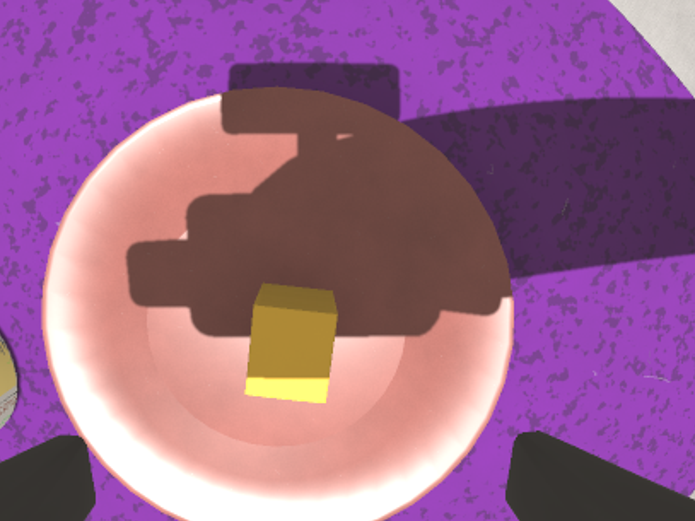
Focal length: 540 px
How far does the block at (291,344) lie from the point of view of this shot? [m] around 0.191 m
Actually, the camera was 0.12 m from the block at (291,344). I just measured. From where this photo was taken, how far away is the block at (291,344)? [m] 0.12 m
